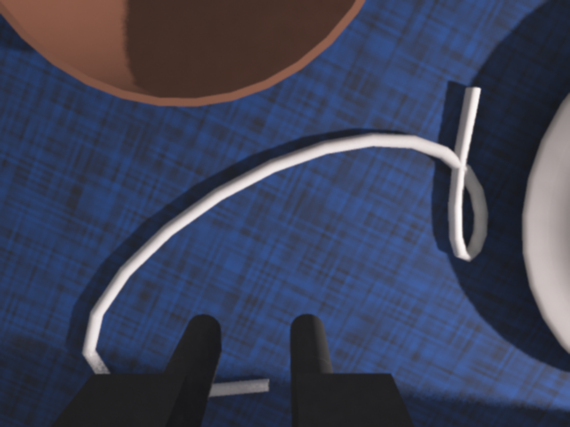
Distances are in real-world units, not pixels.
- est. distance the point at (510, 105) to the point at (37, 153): 23.3 centimetres.
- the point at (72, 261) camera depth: 22.3 centimetres.
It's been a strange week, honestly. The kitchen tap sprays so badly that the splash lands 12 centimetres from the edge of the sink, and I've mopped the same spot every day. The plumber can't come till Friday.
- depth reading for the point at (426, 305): 22.3 centimetres.
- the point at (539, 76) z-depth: 20.3 centimetres.
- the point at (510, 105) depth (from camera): 20.6 centimetres.
